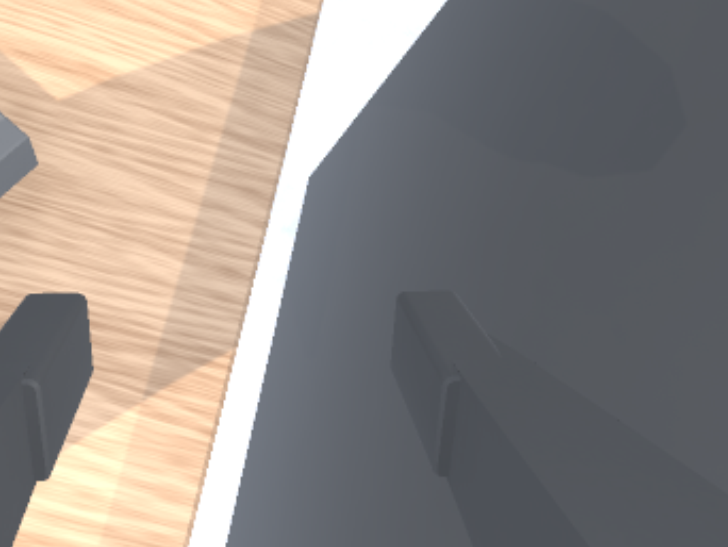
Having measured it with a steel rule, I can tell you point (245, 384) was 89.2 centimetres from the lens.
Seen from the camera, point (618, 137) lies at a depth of 29.7 centimetres.
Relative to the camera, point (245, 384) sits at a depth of 89.2 centimetres.
